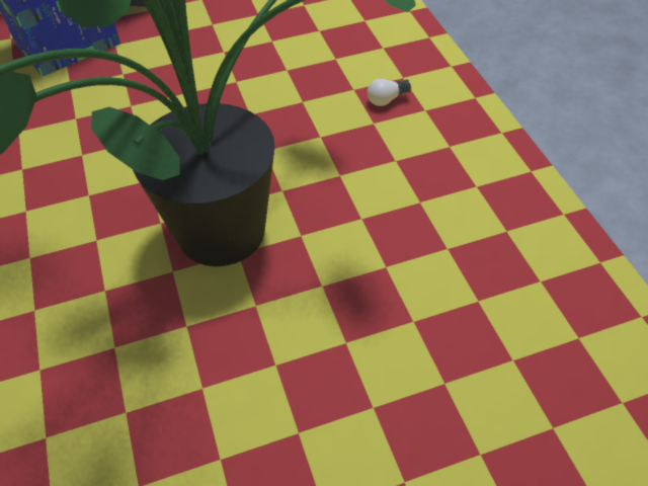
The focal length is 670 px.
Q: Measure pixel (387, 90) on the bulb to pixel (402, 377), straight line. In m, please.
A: 0.25
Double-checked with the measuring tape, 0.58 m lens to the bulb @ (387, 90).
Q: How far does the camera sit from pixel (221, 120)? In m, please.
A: 0.46
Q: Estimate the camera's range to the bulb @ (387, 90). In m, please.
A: 0.58
